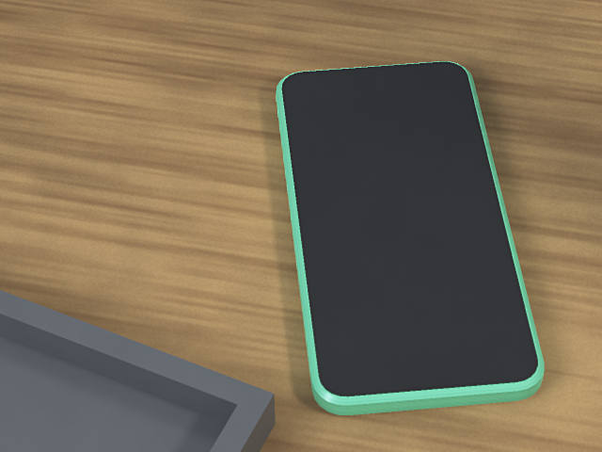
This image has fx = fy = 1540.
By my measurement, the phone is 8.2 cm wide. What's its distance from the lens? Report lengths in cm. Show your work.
True span = 8.2 cm (as stated)
Edges: (294, 250), (509, 223)
Apparent span = sqrt((509 - 294)^2 + (250 - 223)^2) = 217 px
Depth = focal length * true span / apparent span = 1540 * 8.2 / 217 = 58.2 cm
